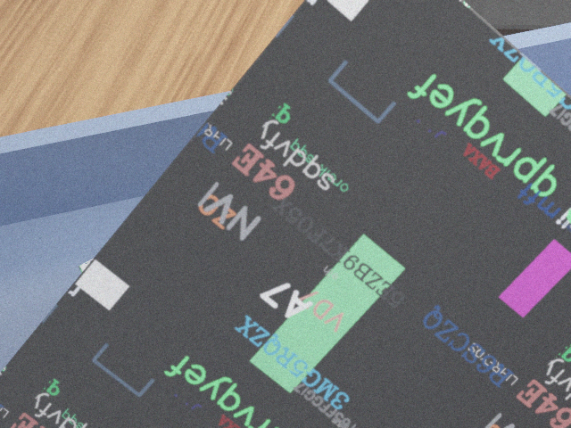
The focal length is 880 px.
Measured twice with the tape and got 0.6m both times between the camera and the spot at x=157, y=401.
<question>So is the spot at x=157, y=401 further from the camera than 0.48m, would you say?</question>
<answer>Yes.</answer>
